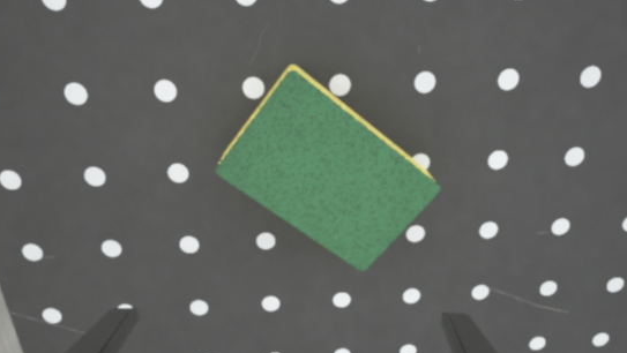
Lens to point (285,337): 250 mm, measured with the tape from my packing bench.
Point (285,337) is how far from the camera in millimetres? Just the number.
250
